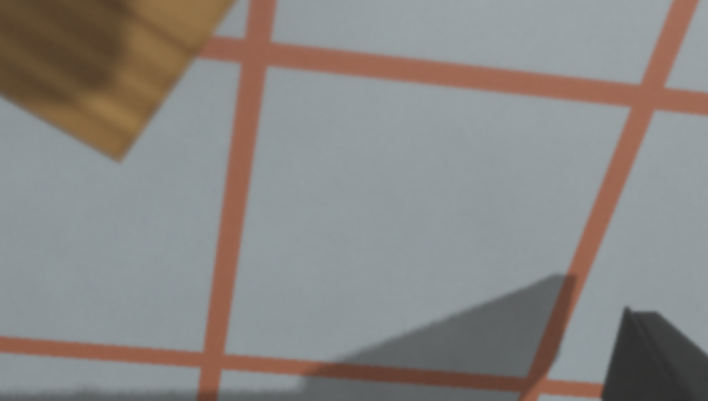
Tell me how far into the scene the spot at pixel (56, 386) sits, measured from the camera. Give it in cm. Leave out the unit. 12.7
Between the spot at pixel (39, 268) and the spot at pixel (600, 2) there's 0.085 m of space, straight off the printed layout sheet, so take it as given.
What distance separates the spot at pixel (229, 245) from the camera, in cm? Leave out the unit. 11.6
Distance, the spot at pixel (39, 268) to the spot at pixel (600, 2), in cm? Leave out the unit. 8.5
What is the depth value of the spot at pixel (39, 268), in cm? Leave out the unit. 11.4
